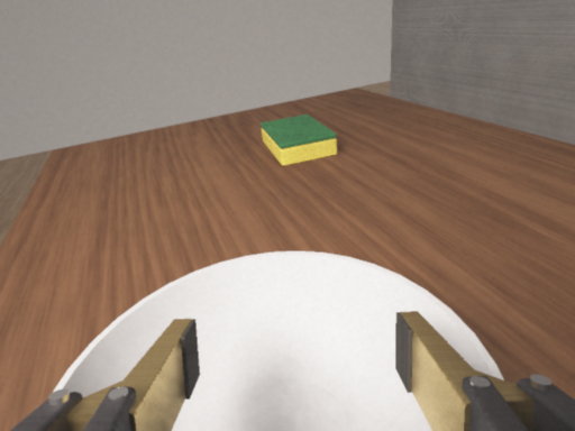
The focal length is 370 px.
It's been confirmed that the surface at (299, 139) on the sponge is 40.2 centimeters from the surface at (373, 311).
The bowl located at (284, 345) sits 27.4 centimeters from the camera.
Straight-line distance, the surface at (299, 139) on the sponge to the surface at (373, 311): 40.2 centimeters.
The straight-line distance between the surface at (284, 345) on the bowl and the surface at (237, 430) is 6.5 centimeters.
